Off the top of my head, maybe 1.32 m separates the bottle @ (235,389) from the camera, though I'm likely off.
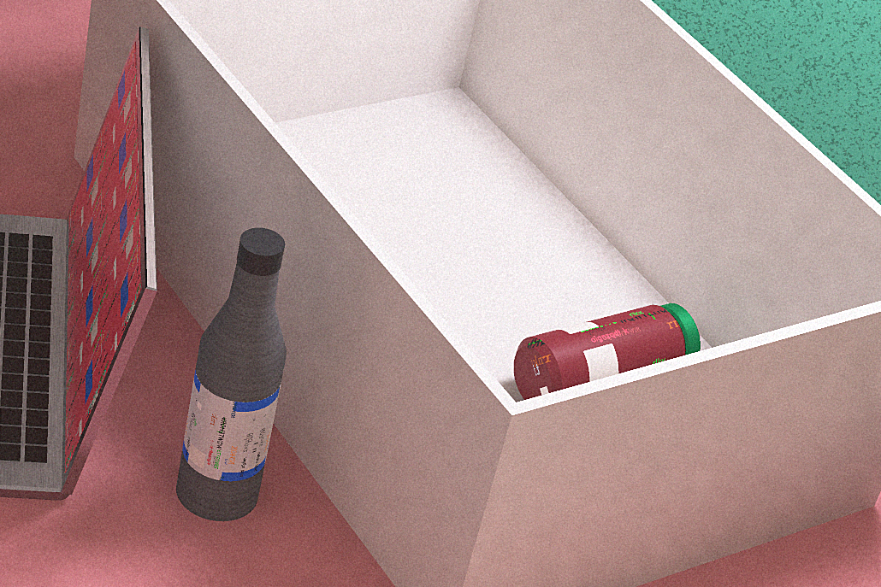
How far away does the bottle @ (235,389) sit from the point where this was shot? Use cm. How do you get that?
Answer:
Physical size ≈ 5.8 cm
Opposite edges: (196, 367), (280, 381)
Size in the image = sqrt((280 - 196)^2 + (381 - 367)^2) = 85 px
Focal length ≈ 2230 px
Depth = focal length * physical size / size in the image = 2230 * 5.8 / 85 = 152.2 cm
